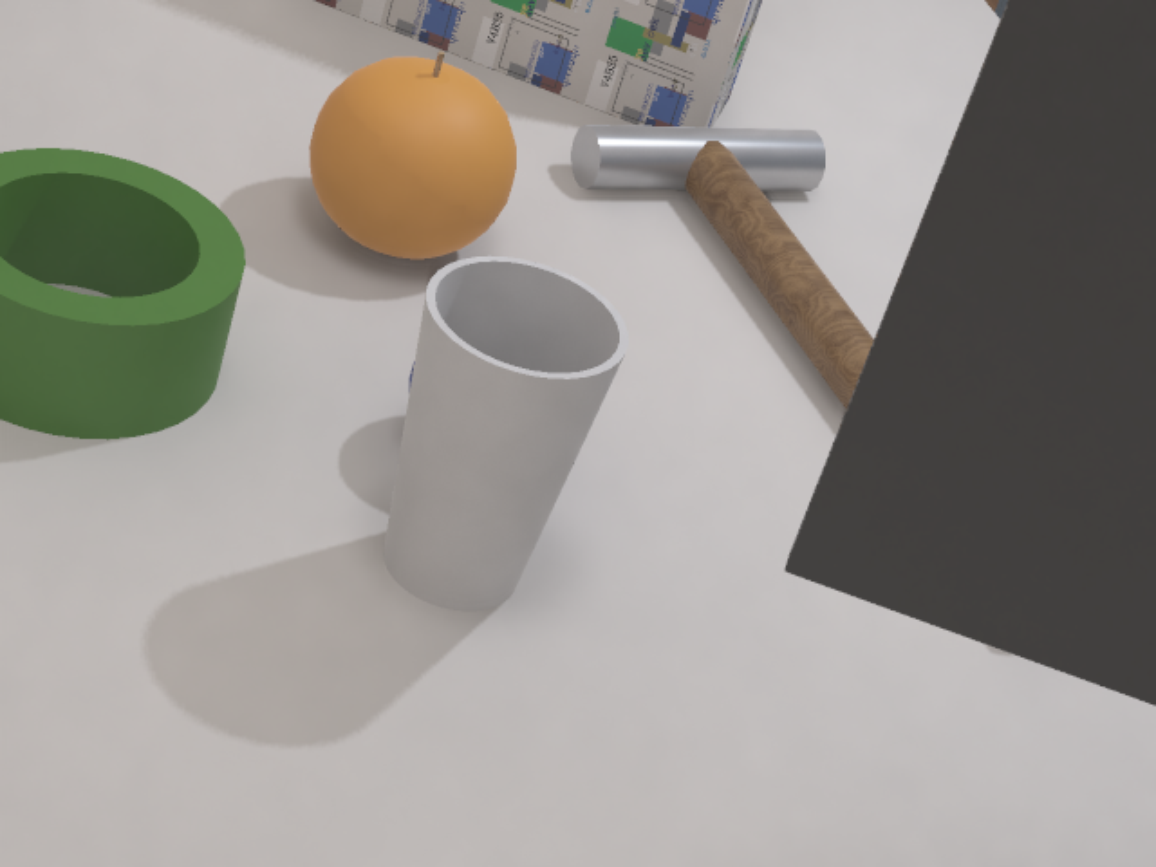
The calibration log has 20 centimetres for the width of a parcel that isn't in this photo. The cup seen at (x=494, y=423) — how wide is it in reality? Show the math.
Distance from the camera: about 91.8 cm
Opposite edges: (404, 420), (579, 449)
Apparent size = sqrt((579 - 404)^2 + (449 - 420)^2) = 177 px
Focal length: about 2850 px
Actual size = distance from the camera * apparent size / focal length = 91.8 * 177 / 2850 = 5.7 cm
